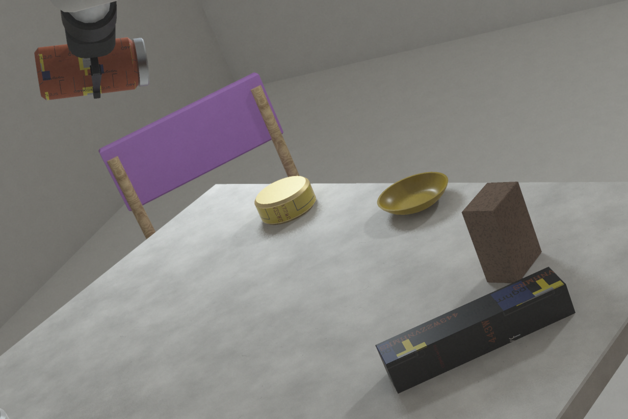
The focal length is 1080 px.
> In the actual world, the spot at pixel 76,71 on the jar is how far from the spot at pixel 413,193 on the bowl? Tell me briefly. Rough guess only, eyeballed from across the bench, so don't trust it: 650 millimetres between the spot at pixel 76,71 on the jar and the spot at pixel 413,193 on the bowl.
Straight line: 474 millimetres.
